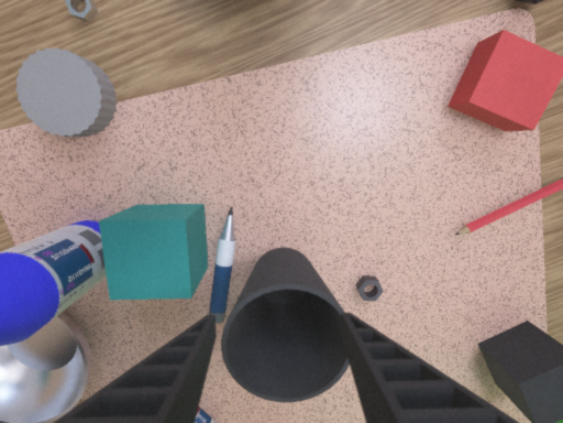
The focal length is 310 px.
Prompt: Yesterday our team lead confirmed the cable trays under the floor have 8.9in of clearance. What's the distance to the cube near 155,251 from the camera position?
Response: 8in.

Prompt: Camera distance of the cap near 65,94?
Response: 8.4in.

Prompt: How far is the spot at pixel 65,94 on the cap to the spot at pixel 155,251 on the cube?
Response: 5in.

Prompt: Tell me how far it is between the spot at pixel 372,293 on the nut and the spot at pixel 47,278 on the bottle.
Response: 9.3in.

